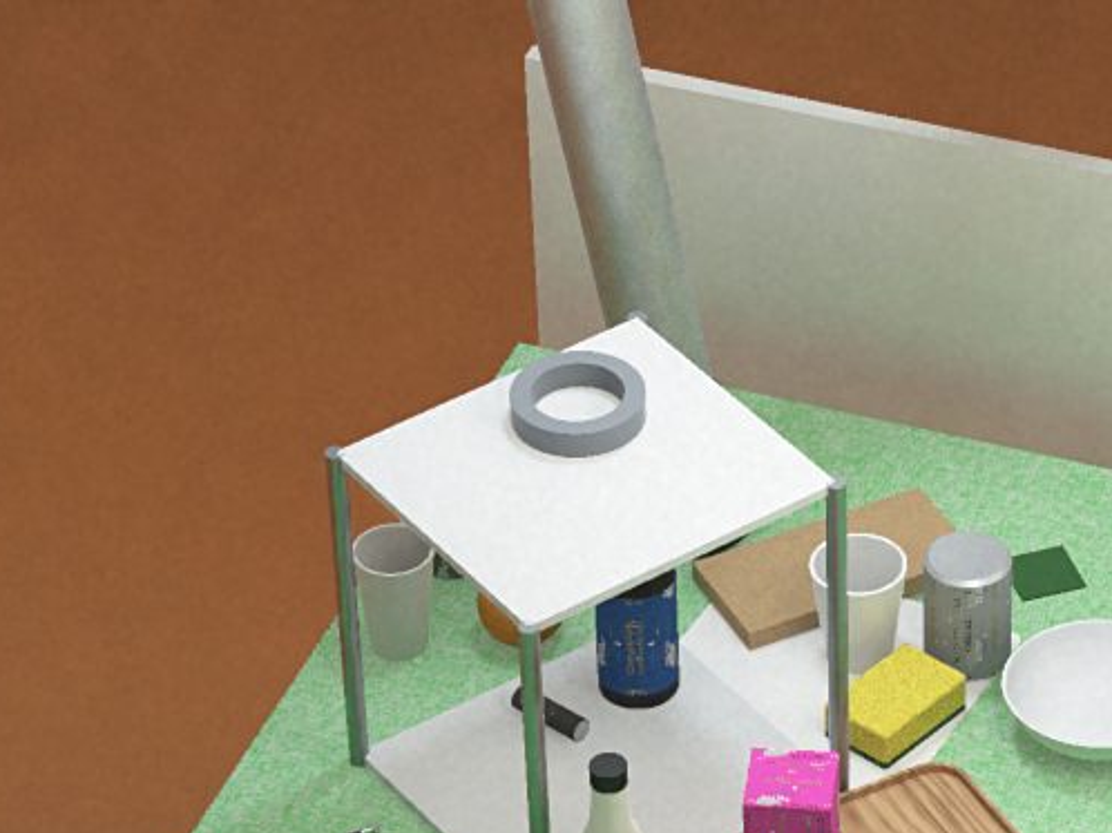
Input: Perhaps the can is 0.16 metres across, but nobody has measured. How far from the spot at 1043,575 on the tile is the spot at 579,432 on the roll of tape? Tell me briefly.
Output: Around 0.57 metres.
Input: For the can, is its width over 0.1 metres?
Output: Nope
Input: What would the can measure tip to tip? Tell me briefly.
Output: I make the can about 0.12 metres.
